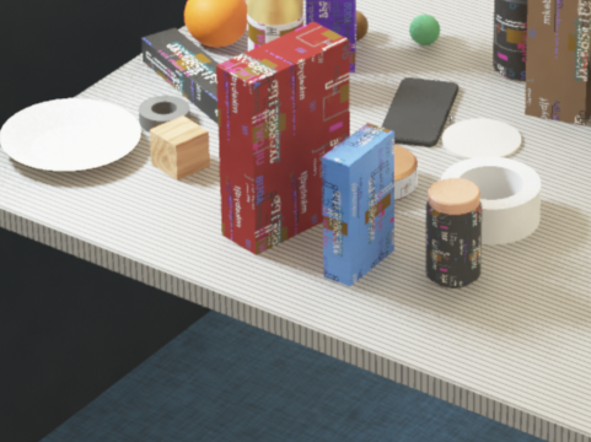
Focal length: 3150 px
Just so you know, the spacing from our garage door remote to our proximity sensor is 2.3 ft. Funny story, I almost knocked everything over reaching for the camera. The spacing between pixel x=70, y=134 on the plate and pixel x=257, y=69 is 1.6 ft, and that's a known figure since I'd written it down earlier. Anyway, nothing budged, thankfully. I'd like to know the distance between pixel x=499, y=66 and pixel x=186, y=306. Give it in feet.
Roughly 3.6 ft
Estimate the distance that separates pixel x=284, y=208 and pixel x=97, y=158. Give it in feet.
Roughly 1.2 ft
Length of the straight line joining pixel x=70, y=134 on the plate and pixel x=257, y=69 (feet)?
1.6 ft
